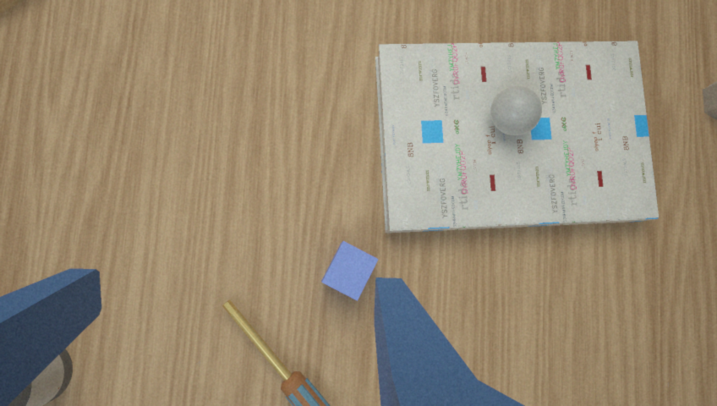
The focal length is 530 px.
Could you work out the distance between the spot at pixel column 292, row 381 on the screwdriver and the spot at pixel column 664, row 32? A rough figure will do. I get 46 cm.
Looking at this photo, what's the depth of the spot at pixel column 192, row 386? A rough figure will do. Approximately 42 cm.
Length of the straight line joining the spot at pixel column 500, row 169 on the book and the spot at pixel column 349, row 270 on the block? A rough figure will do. The distance is about 15 cm.
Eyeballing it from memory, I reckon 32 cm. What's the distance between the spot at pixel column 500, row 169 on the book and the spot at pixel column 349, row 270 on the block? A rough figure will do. 15 cm
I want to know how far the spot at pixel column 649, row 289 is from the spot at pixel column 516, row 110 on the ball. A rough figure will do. Around 21 cm.
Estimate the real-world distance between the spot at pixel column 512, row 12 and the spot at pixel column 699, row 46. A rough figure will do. approx 18 cm
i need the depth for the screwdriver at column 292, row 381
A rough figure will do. That's 41 cm.
